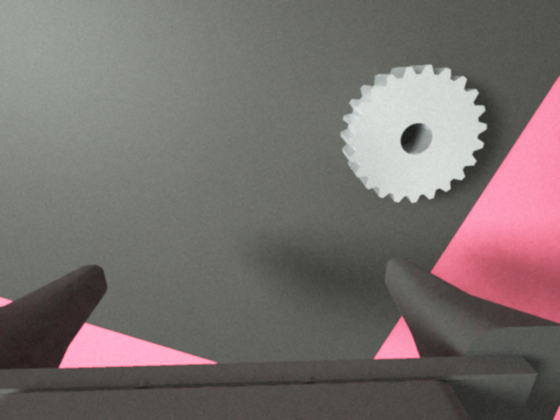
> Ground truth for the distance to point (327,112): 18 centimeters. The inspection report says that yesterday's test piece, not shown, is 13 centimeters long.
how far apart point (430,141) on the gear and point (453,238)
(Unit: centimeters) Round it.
7 centimeters
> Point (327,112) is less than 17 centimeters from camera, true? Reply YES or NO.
NO
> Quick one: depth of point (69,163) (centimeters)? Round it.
19 centimeters
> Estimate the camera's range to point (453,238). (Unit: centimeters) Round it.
21 centimeters
